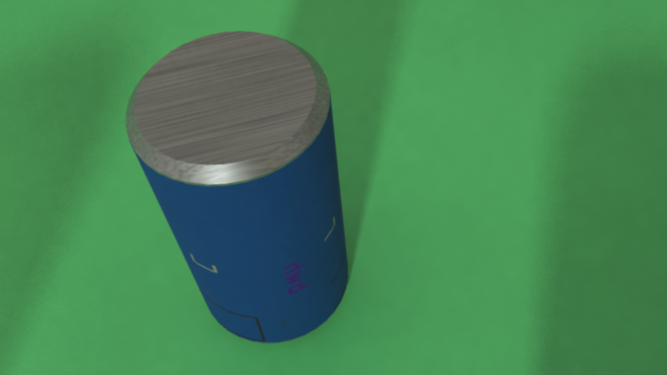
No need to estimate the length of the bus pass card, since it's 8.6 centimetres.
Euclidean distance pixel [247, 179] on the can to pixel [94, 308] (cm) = 15.1
